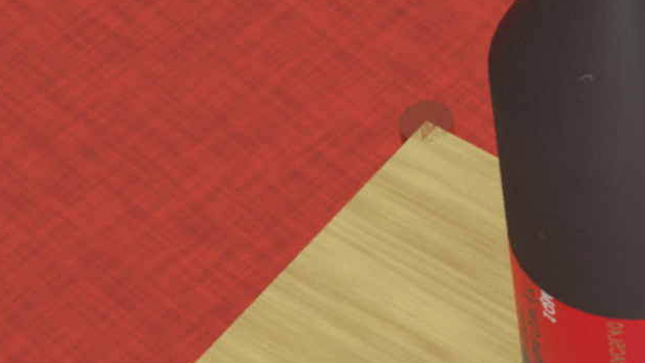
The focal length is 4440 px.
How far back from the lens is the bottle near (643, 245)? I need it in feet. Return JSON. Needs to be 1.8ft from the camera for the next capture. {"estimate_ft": 4.6}
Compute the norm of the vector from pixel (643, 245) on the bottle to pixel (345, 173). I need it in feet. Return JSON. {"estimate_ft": 2.3}
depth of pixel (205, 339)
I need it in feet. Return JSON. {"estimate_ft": 6.7}
